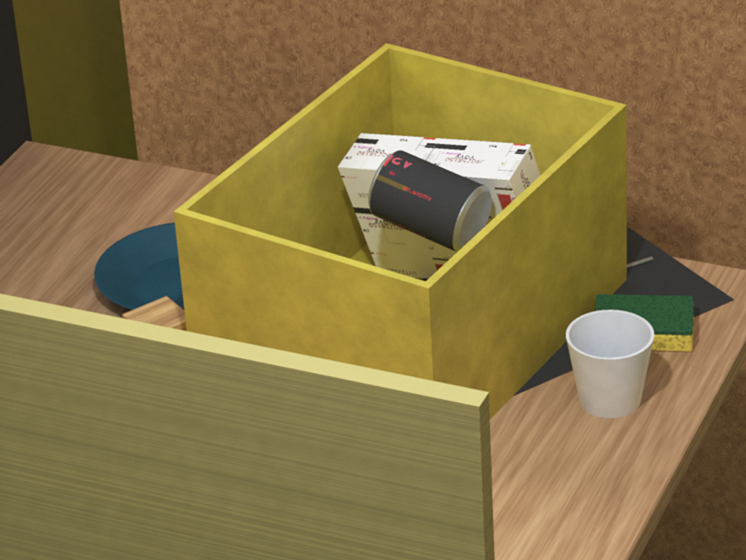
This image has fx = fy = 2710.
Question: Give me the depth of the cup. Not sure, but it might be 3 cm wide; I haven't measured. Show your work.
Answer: Physical size ≈ 7.7 cm
Endpoints: (572, 364), (648, 364)
Apparent size = 648 - 572 = 76 px
Distance from the camera = focal length * physical size / apparent size = 2710 * 7.7 / 76 = 274.6 cm
